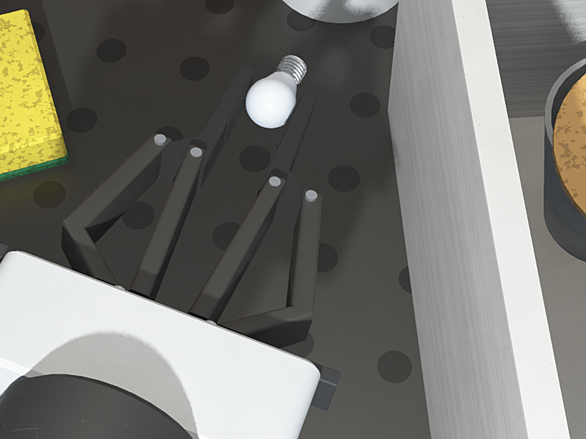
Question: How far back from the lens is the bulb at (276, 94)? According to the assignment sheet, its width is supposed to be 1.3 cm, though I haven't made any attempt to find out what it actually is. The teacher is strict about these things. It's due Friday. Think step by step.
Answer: True size ≈ 1.8 cm
Edges: (257, 81), (296, 99)
Size in the image = √((296 − 257)² + (99 − 81)²) = 43 px
Focal length ≈ 1290 px
Distance = focal length × true size / size in the image = 1290 × 1.8 / 43 = 54.0 cm
